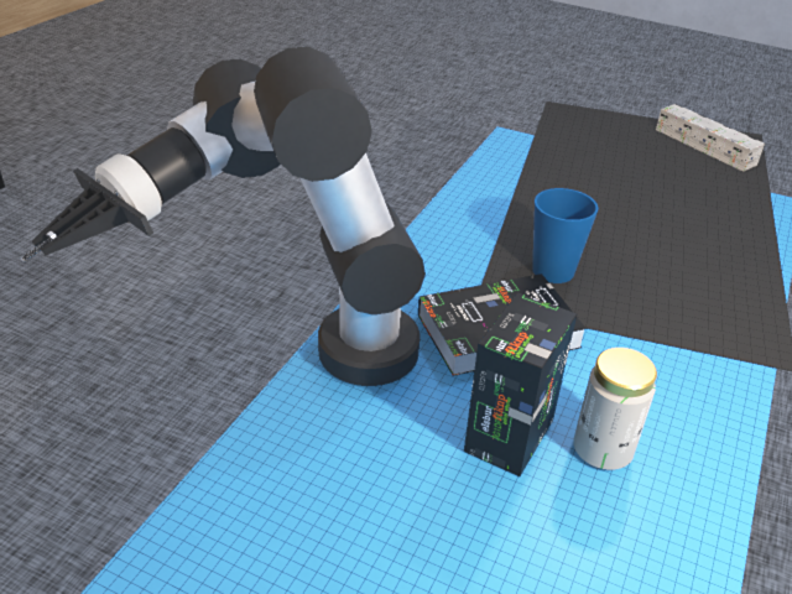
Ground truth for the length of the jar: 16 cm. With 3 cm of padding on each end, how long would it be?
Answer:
It works out to 22 cm.
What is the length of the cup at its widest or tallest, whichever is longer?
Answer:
15.7 cm.
